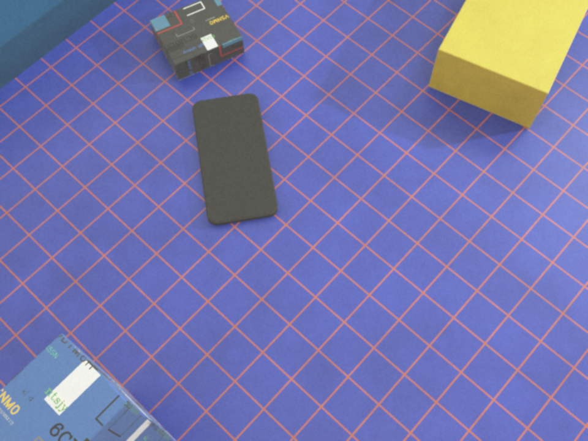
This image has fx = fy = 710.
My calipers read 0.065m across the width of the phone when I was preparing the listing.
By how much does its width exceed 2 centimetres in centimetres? 4.5
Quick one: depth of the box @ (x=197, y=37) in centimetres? 70.6
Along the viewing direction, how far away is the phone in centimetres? 66.8
